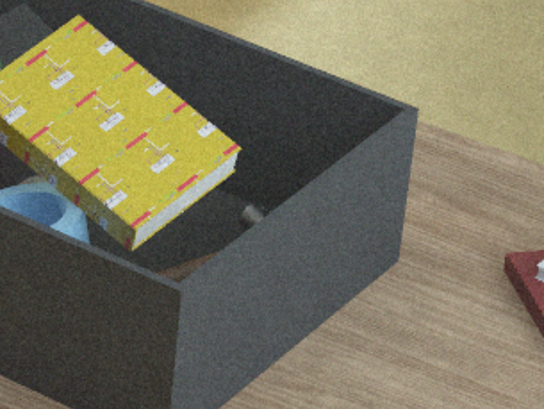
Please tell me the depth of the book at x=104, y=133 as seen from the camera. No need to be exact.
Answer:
About 3.3 meters
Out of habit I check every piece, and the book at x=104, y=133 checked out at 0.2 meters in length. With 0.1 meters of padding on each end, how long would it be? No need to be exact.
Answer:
0.4 meters
